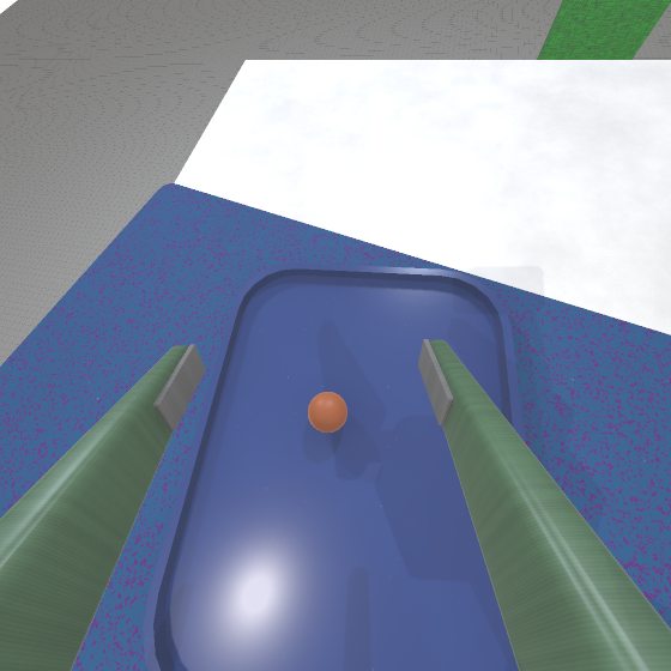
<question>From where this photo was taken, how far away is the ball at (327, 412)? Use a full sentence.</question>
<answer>Relative to the camera, the ball at (327, 412) sits at a depth of 6.7 in.</answer>
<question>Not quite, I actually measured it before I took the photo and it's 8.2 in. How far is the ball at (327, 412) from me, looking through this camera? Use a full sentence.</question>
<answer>Seen from the camera, the ball at (327, 412) lies at a depth of 8.2 in.</answer>
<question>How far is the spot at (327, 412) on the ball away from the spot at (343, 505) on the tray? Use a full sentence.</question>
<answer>The segment joining the spot at (327, 412) on the ball and the spot at (343, 505) on the tray has a length of 2.8 in.</answer>
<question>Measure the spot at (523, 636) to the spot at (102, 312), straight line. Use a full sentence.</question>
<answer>The distance from the spot at (523, 636) to the spot at (102, 312) is 15.5 in.</answer>
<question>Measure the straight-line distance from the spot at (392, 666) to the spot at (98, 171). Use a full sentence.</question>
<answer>The vector from the spot at (392, 666) to the spot at (98, 171) has a length of 123.3 in.</answer>
